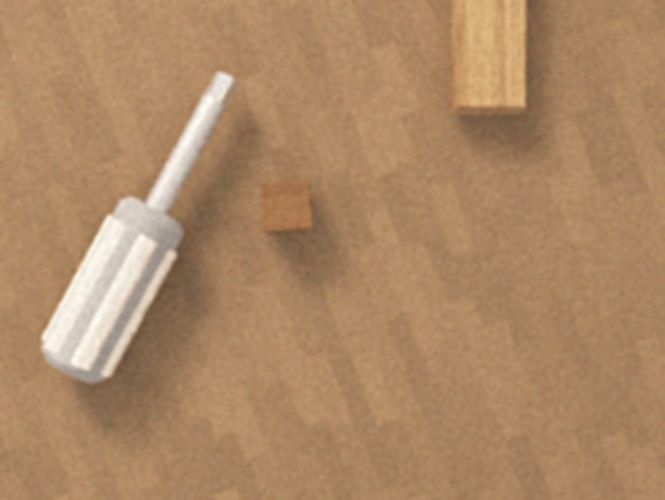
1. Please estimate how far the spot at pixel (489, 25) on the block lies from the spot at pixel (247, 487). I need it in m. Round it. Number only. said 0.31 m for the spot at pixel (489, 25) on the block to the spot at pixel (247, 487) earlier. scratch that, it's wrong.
0.19
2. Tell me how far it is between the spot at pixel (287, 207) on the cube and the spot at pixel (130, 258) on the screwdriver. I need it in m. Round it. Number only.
0.06
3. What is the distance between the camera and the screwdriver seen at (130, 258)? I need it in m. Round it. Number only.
0.37
